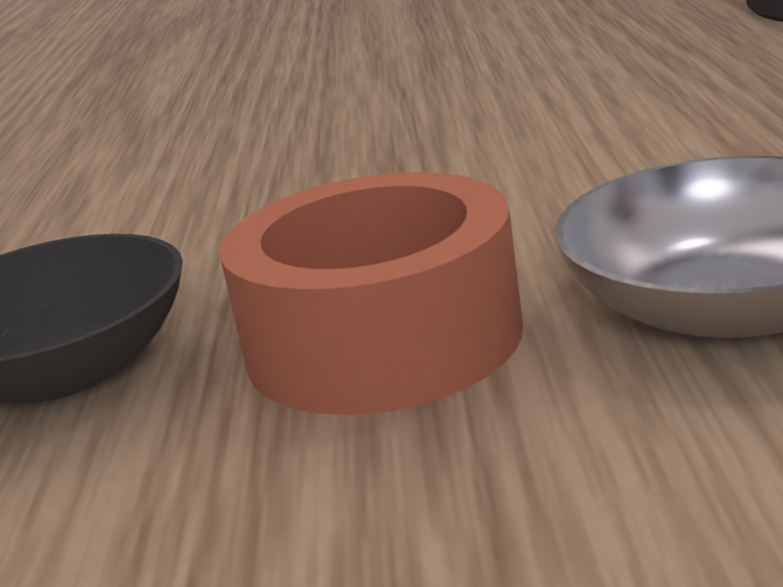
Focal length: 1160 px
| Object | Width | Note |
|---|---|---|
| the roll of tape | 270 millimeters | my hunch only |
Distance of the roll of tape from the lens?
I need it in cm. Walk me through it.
True size ≈ 10.1 cm
Endpoints: (234, 315), (516, 272)
Size in pixels = √((516 − 234)² + (315 − 272)²) = 285 px
Depth = focal length × true size ÷ size in pixels = 1160 × 10.1 ÷ 285 = 41.1 cm
